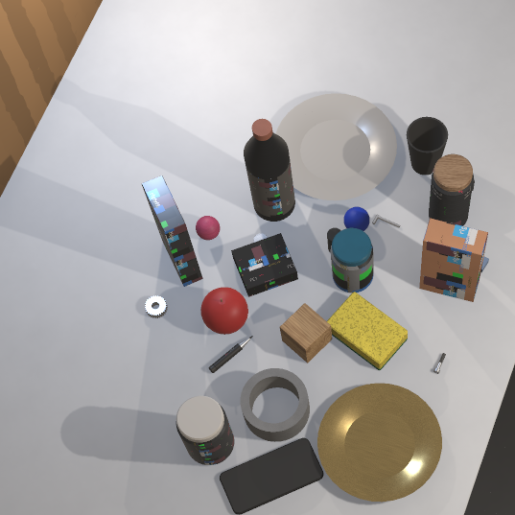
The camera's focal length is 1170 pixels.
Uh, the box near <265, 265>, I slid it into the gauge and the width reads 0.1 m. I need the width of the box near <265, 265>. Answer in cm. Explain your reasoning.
Physical size = 10.0 cm (from the question)
There's nothing to calculate: the width is 10.0 cm.
